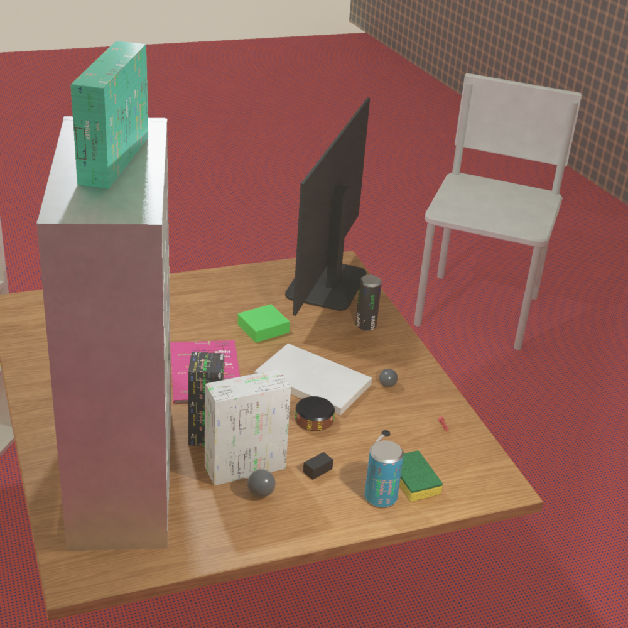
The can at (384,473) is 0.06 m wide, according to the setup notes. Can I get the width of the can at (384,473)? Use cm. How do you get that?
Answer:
Real size = 6.0 cm (as stated)
No estimate is needed, so the answer is 6.0 cm.
